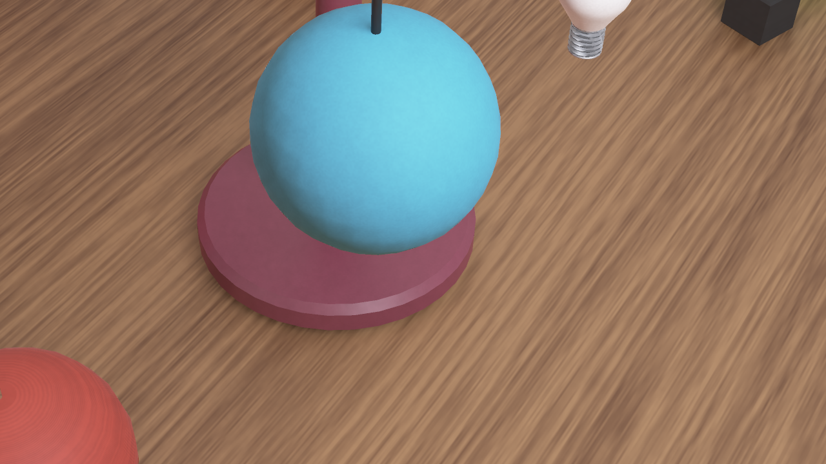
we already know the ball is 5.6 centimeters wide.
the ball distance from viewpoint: 28.9 centimeters
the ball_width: 5.6 centimeters
